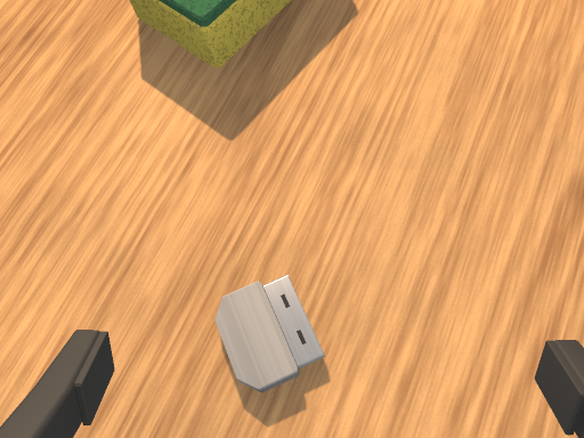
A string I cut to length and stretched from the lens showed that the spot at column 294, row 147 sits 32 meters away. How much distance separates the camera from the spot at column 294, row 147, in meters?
I think there's been a mix-up: it looks like 0.236 meters, not 32 meters.
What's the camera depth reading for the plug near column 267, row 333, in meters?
approximately 0.194 meters
